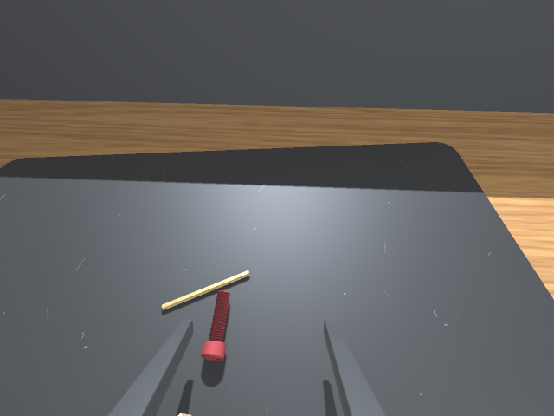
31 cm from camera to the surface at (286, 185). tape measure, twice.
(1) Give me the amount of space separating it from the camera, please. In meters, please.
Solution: 0.31 m
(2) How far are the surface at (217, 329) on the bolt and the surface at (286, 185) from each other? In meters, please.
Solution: 0.161 m
